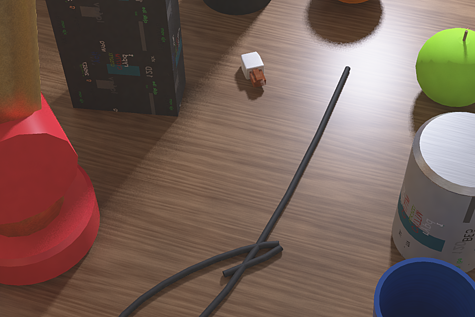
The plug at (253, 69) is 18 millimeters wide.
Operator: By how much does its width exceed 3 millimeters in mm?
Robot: 15 millimeters
